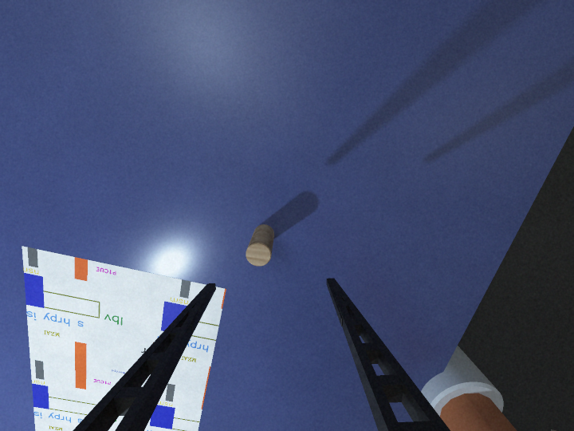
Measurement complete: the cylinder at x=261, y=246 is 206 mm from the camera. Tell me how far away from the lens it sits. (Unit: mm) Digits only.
206
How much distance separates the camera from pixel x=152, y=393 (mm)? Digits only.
83
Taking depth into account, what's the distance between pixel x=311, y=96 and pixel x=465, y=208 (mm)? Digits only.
214
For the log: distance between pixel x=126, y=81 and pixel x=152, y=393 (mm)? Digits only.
264
